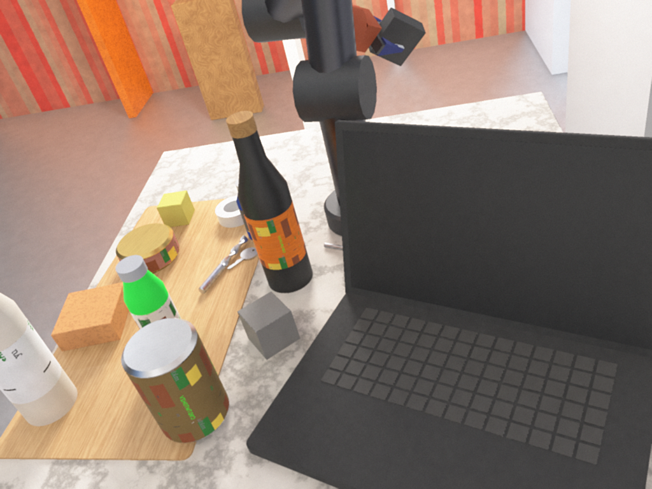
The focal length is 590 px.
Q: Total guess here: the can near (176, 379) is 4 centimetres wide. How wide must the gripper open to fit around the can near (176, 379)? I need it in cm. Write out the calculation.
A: Distance from the camera ≈ 56.7 cm
Opposite edges: (143, 400), (210, 360)
Size in pixels = √((210 − 143)² + (400 − 360)²) = 78 px
Physical size = distance from the camera × size in pixels ÷ focal length = 56.7 × 78 ÷ 590 = 7.5 cm
